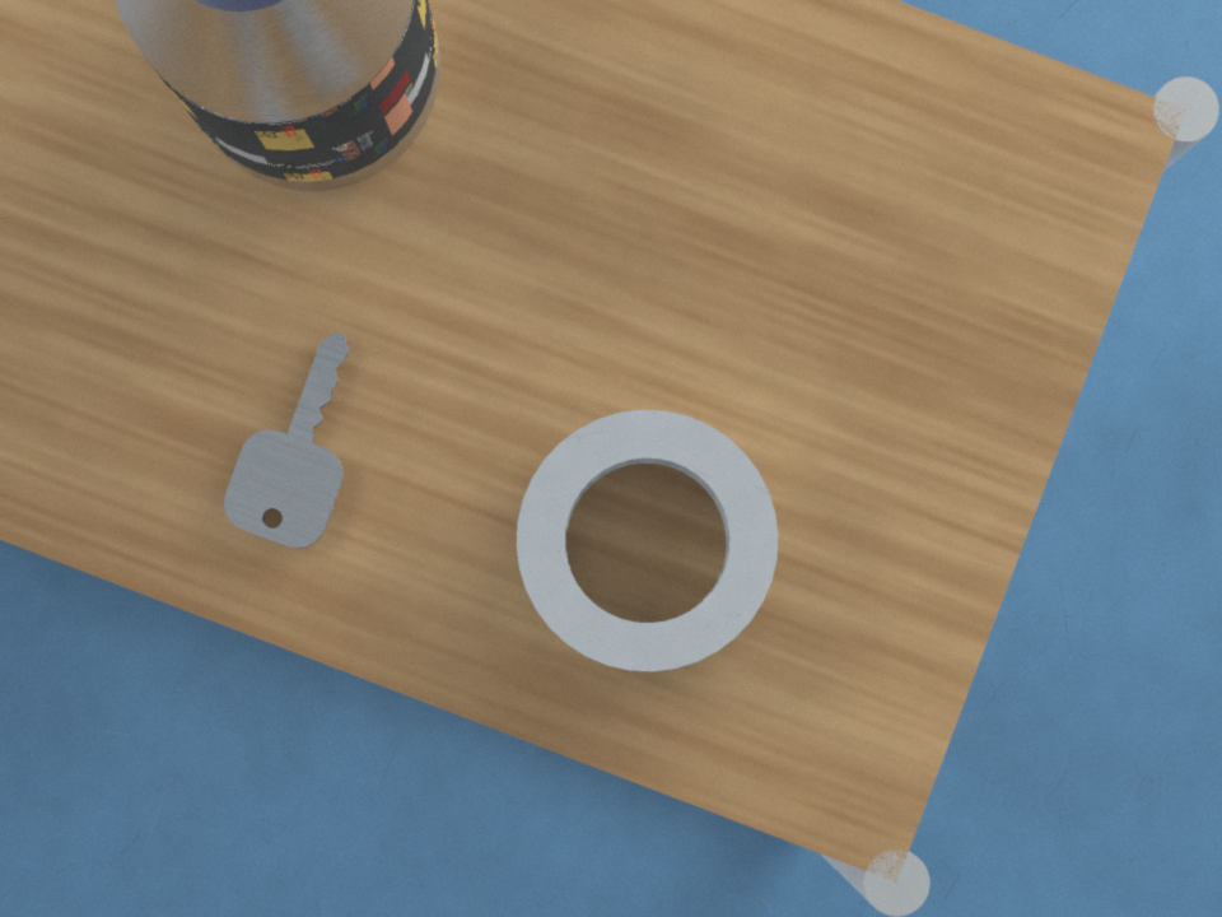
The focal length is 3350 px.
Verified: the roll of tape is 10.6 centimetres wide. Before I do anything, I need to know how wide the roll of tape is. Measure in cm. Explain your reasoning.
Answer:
Physical span = 10.6 cm (your figure)
There's nothing to calculate: the width is 10.6 cm.
